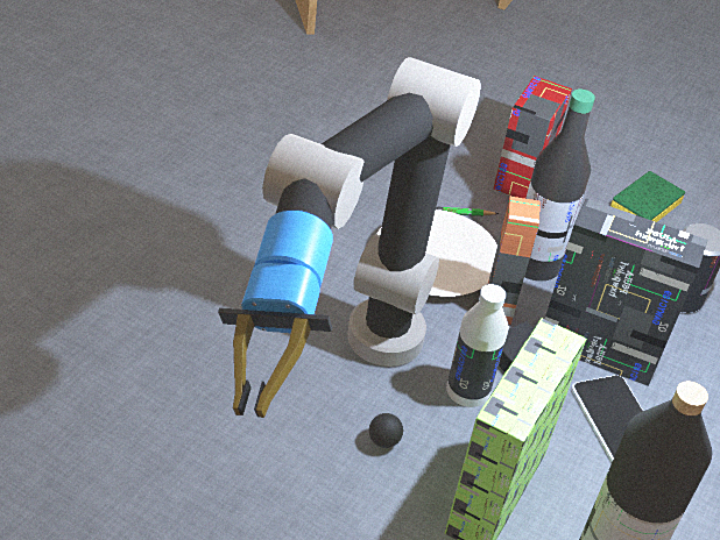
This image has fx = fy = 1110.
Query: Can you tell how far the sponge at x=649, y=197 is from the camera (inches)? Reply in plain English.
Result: It's roughly 69.1 inches from the lens.
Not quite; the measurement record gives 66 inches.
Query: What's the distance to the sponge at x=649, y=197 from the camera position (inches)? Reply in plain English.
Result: You said it's 66 inches.
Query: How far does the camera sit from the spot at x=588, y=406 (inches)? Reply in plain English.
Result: The depth is 54.5 inches.
